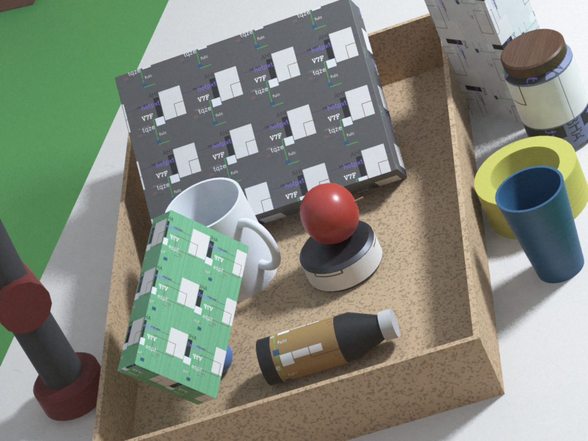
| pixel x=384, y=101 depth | 2.3 meters. |
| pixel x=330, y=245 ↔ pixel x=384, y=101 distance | 0.2 meters. |
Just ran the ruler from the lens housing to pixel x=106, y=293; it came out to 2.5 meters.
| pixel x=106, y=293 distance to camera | 2.5 meters. |
